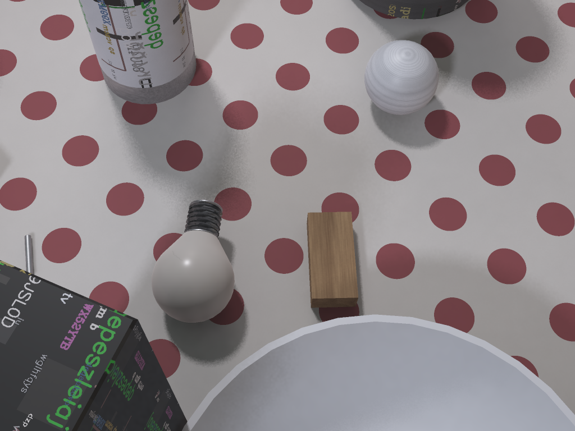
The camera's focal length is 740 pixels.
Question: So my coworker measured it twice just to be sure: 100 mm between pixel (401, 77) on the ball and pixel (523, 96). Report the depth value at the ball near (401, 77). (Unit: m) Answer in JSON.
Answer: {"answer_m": 0.451}

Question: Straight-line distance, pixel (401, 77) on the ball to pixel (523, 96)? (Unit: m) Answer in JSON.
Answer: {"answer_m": 0.1}

